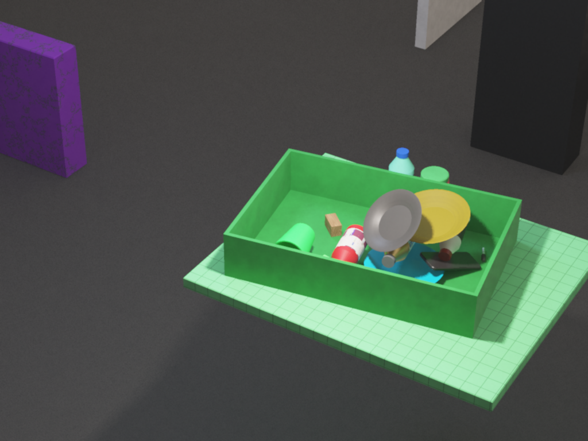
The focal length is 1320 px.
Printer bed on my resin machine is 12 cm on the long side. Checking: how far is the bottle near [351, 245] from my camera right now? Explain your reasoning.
Real span ≈ 5.8 cm
Endpoints: (341, 238), (363, 251)
Apparent span = sqrt((363 - 341)^2 + (251 - 238)^2) = 26 px
Distance from the camera = focal length * real span / apparent span = 1320 * 5.8 / 26 = 294.5 cm
